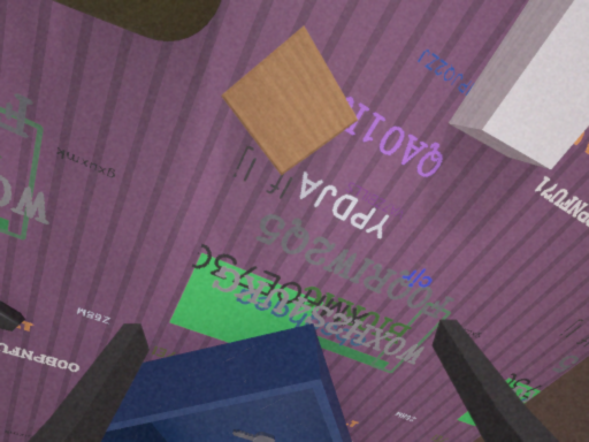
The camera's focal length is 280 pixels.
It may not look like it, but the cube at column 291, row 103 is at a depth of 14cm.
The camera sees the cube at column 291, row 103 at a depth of 14cm.
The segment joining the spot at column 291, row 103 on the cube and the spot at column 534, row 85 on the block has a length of 14cm.
